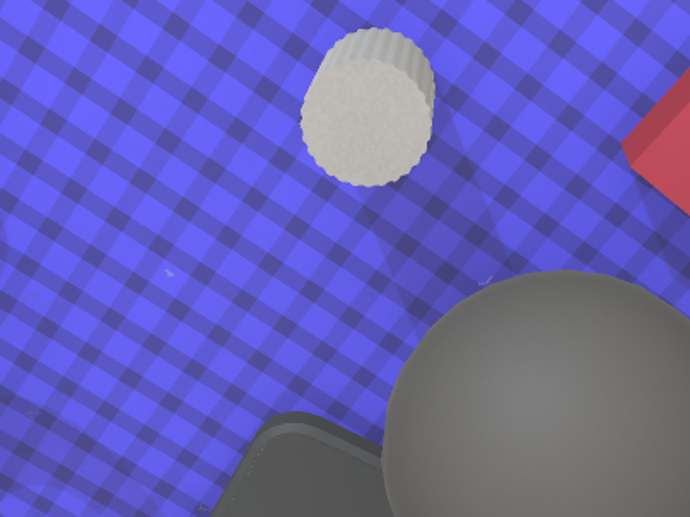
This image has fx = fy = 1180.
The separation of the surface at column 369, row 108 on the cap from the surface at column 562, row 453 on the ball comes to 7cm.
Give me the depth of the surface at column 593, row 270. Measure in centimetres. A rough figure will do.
about 25cm
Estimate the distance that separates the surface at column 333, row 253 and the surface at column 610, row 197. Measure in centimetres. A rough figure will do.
about 6cm
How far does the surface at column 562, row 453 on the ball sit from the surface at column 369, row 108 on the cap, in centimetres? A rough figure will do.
7cm
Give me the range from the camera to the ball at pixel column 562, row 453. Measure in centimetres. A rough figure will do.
about 19cm
